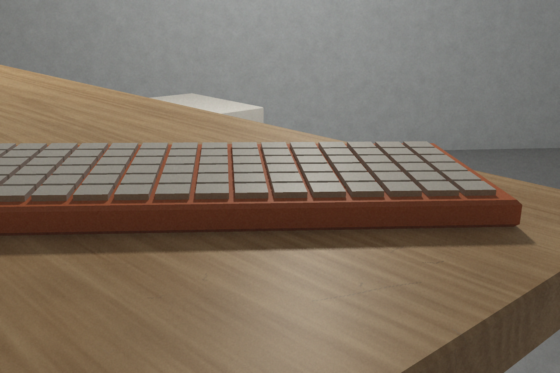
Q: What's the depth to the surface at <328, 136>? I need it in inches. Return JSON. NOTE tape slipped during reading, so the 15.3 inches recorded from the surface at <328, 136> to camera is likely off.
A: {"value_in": 147.7}
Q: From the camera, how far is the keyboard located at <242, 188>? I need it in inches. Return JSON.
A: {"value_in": 12}
